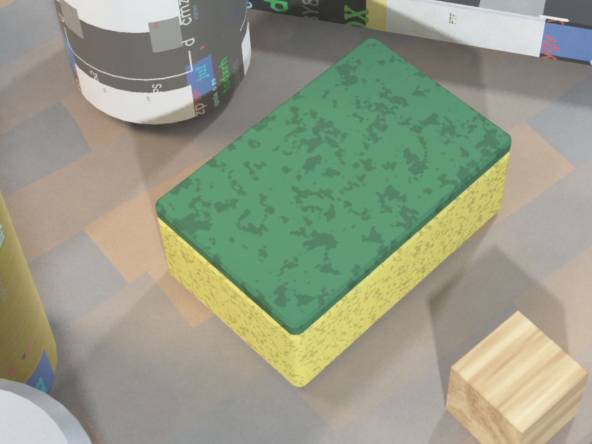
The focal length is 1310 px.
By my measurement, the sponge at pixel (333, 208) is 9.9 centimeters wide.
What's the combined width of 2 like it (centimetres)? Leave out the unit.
19.8

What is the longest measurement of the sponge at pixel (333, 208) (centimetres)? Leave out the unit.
14.3

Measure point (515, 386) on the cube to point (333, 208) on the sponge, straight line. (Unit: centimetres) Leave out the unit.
10.4

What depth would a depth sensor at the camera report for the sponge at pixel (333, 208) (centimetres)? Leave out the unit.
54.7

